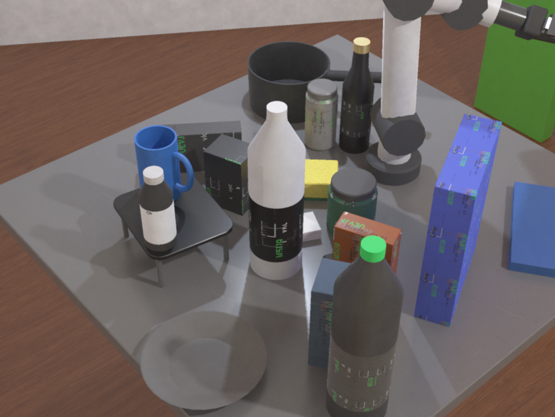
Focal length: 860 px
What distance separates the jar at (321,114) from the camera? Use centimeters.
162 centimetres

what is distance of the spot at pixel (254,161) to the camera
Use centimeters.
127 centimetres

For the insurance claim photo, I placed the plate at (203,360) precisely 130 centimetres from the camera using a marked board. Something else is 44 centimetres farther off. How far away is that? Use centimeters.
174 centimetres

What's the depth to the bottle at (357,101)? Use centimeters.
162 centimetres

